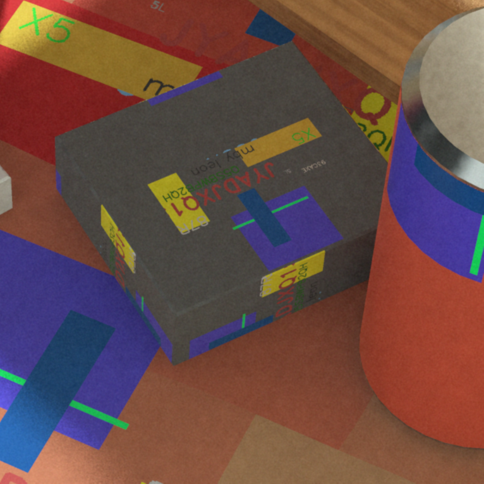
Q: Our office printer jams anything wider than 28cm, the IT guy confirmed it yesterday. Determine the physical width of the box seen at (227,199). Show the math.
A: Distance from the camera ≈ 66.0 cm
Opposite edges: (102, 256), (368, 138)
Apparent span = √((368 − 102)² + (256 − 138)²) = 291 px
Focal length ≈ 2190 px
True span = distance from the camera × apparent span ÷ focal length = 66.0 × 291 ÷ 2190 = 8.8 cm
